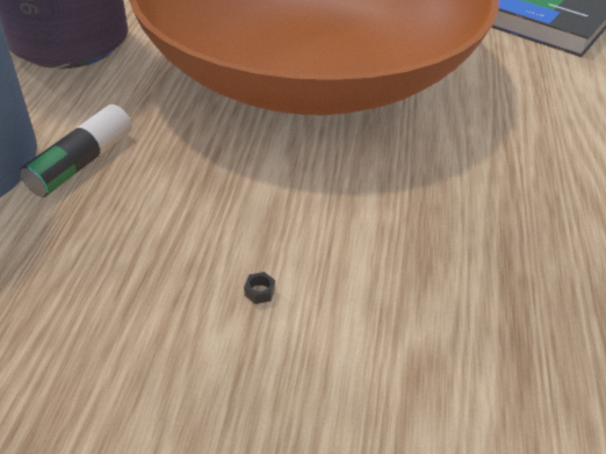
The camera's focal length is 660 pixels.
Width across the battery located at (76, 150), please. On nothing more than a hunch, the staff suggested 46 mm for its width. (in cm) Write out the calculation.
Distance ≈ 26.4 cm
Edge pixels: (65, 136), (87, 164)
Span in pixels = √((87 − 65)² + (164 − 136)²) = 36 px
True span = distance × span in pixels / focal length = 26.4 × 36 / 660 = 1.4 cm
